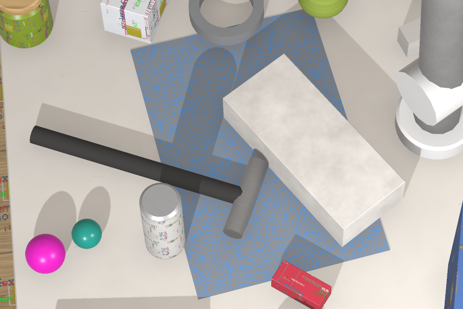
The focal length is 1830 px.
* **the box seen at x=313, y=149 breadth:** 0.12 metres.
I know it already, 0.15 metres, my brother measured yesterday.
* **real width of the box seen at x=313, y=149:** 0.15 metres.
